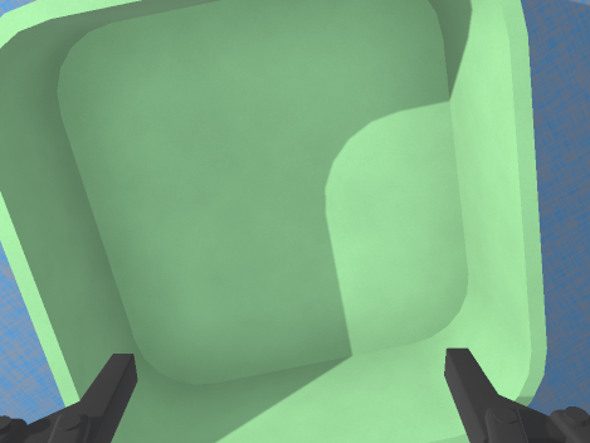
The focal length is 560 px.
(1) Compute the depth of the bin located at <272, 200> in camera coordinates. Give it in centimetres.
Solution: 28 centimeters
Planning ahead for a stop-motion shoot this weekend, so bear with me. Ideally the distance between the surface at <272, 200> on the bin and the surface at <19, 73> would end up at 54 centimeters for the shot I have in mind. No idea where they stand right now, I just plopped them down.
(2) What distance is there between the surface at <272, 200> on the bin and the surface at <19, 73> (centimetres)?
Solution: 12.4 centimeters
